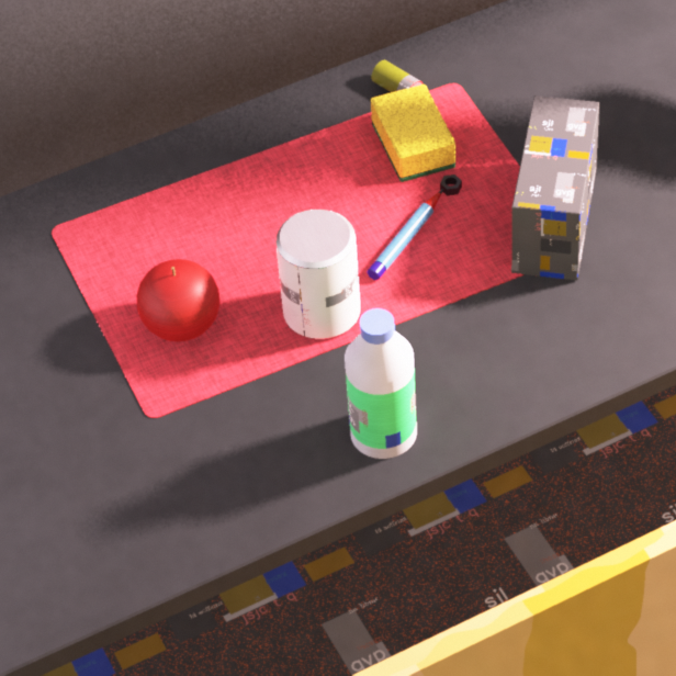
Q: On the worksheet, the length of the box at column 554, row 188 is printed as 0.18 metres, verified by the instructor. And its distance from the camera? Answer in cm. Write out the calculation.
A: Real span = 18.0 cm (from the question)
Opposite edges: (539, 276), (568, 99)
Apparent span = √((568 - 539)² + (276 - 99)²) = 179 px
Focal length ≈ 2250 px
Distance from the camera = focal length · real span / apparent span = 2250 · 18.0 / 179 = 226.3 cm
